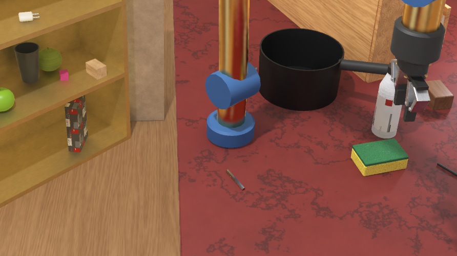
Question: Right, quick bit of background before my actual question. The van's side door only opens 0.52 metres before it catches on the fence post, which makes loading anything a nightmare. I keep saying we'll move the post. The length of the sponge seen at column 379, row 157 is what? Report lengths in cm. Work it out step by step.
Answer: Distance from the camera ≈ 123.0 cm
Opposite edges: (353, 161), (404, 152)
Apparent size = √((404 - 353)² + (161 - 152)²) = 52 px
Focal length ≈ 690 px
Real size = distance from the camera × apparent size / focal length = 123.0 × 52 / 690 = 9.3 cm
